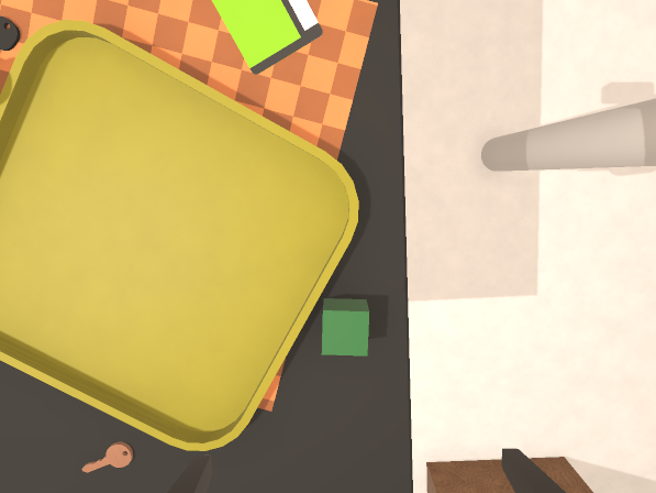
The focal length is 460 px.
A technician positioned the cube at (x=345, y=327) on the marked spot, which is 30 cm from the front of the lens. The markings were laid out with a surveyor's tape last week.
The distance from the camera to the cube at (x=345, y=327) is 30 cm.
